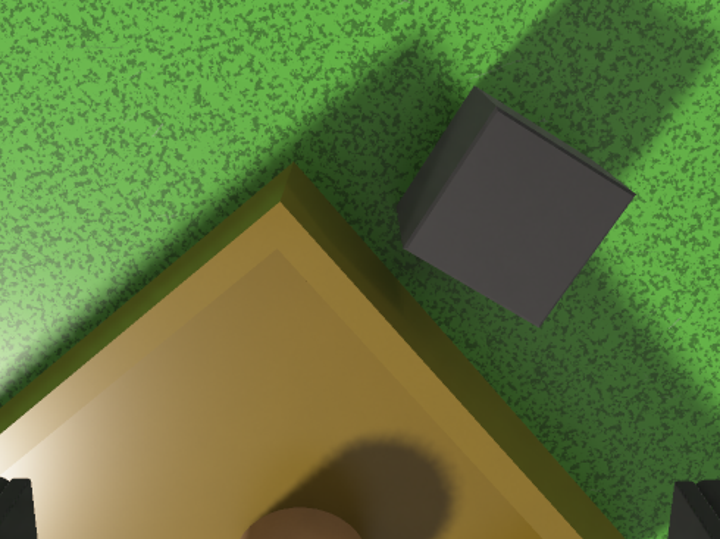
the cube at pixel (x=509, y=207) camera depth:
18.9 cm
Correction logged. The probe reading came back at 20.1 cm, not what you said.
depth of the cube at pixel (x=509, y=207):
20.1 cm
